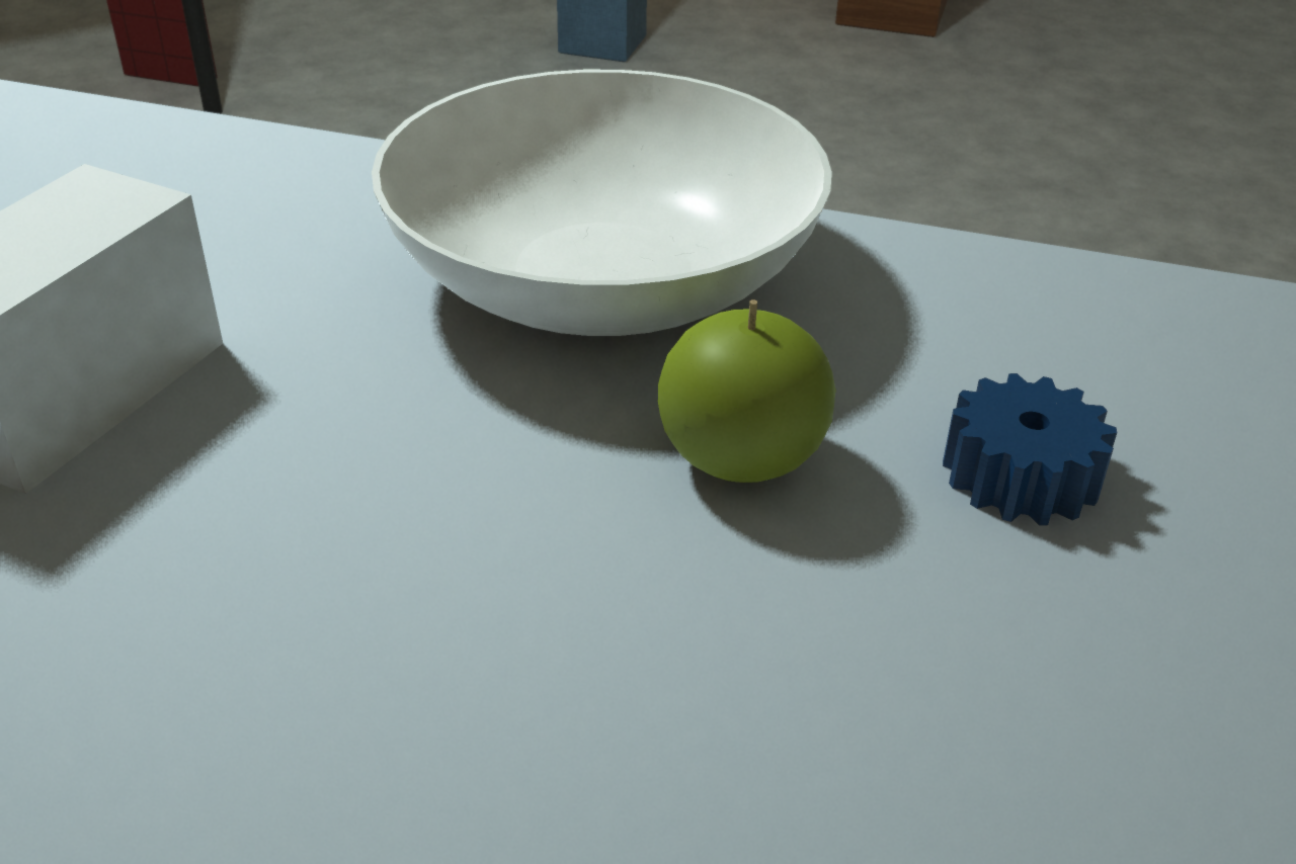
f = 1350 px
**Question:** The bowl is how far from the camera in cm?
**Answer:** ~60.9 cm.

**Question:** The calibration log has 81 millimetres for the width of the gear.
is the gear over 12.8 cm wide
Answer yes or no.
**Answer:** No.

